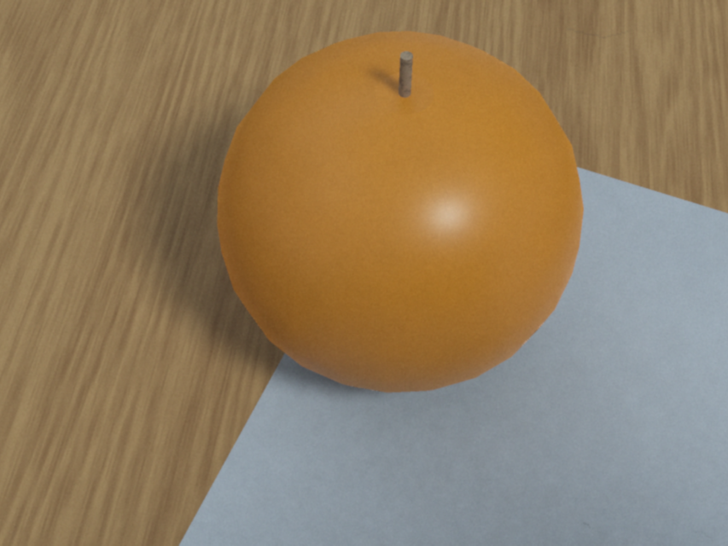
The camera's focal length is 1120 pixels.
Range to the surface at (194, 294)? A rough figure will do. about 29 centimeters
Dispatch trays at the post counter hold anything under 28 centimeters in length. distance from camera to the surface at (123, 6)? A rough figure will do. about 36 centimeters
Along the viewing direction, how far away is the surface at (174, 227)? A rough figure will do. about 30 centimeters
